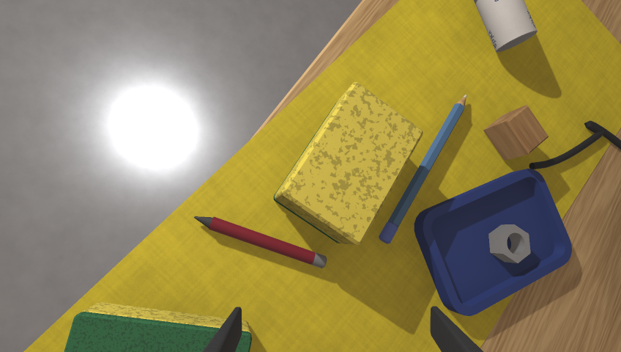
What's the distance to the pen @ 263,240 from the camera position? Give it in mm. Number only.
232
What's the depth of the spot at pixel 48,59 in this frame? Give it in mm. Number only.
906
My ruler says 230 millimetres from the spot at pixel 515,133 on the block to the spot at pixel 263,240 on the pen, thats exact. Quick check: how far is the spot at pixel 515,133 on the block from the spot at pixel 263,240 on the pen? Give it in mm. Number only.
230
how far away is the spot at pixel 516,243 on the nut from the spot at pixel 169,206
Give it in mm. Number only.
914
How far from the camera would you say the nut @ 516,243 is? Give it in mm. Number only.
304
